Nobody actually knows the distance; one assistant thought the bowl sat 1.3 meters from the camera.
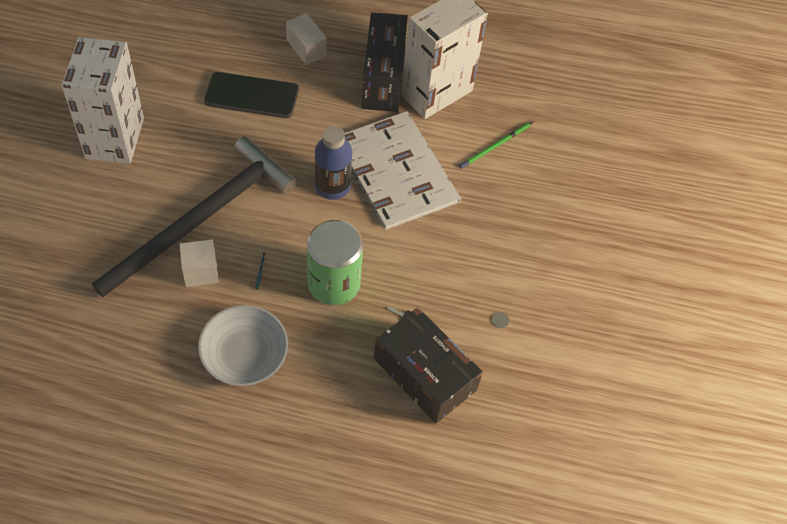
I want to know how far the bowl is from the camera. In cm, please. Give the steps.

Real span ≈ 12.0 cm
Edge pixels: (198, 345), (287, 345)
Span in the image = 287 - 198 = 89 px
Focal length ≈ 1030 px
Distance from the camera = focal length * real span / span in the image = 1030 * 12.0 / 89 = 138.9 cm
